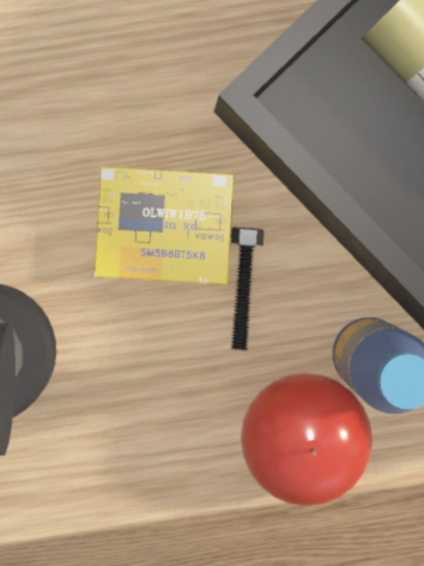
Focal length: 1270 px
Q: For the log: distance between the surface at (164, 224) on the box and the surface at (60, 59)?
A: about 13.2 cm
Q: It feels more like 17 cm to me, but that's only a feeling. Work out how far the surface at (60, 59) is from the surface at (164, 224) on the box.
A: about 13.2 cm
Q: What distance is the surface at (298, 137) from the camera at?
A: about 83.7 cm
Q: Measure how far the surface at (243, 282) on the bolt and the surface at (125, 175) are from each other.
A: about 10.4 cm
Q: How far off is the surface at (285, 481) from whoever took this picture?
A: about 78.2 cm
